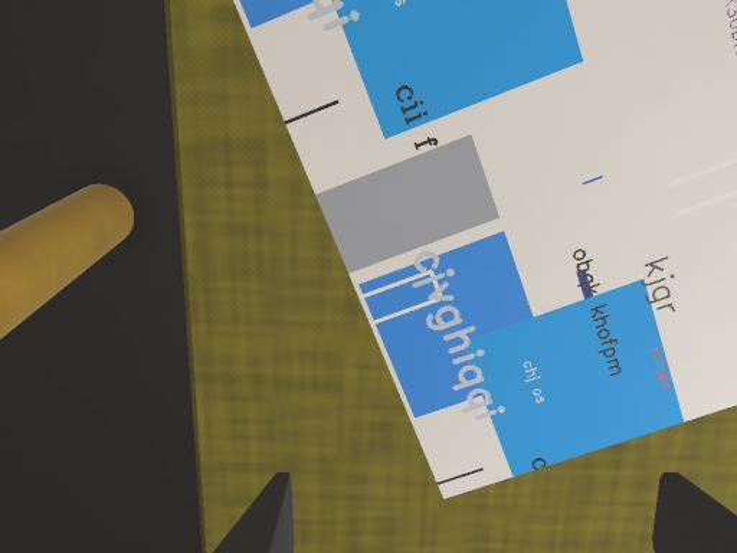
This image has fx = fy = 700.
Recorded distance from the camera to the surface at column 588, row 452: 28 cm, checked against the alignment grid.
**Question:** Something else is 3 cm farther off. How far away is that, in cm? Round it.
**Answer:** Going by the figure you gave, it's 31 cm.

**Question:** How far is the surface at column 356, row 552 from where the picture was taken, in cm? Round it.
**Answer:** Depth: 30 cm.

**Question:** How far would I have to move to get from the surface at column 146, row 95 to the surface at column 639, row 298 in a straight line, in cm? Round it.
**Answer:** Straight line: 103 cm.

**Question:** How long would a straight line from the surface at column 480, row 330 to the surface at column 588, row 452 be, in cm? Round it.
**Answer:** I get 7 cm.

